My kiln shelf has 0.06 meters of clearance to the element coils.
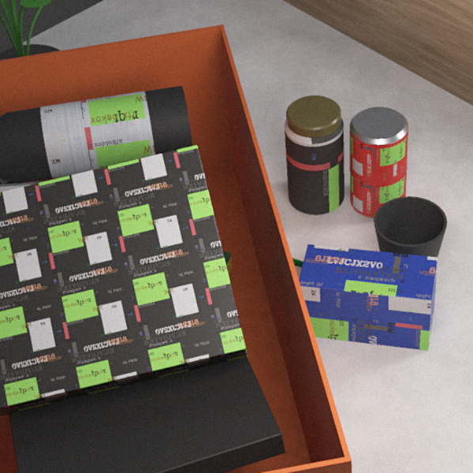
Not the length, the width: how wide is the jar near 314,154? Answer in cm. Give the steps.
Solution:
Depth ≈ 137.8 cm
Edges: (286, 155), (343, 154)
Size in pixels = √((343 − 286)² + (155 − 154)²) = 57 px
Focal length ≈ 1200 px
True size = depth × size in pixels / focal length = 137.8 × 57 / 1200 = 6.5 cm
